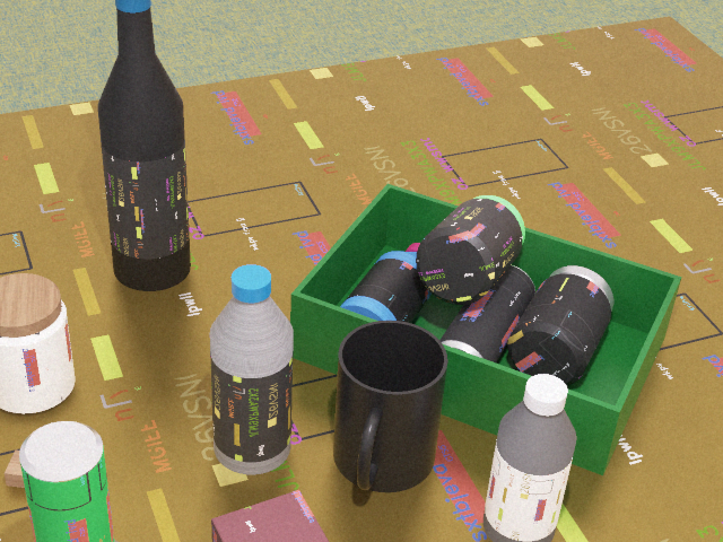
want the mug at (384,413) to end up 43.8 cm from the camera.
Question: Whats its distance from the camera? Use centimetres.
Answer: around 92.2 cm

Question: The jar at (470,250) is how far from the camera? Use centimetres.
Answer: around 103.2 cm

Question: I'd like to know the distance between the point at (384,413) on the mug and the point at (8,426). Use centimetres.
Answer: around 33.1 cm

